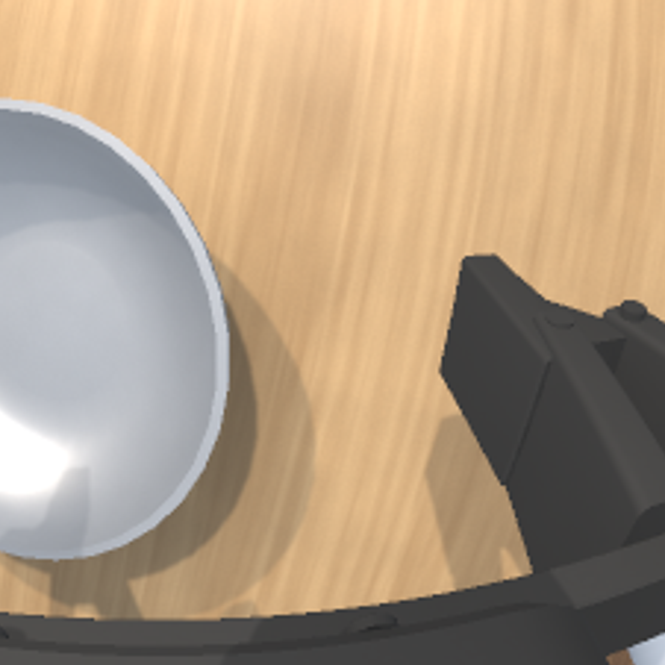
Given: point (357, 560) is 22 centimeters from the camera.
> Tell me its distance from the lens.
22 centimeters
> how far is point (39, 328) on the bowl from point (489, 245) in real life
14.8 centimeters
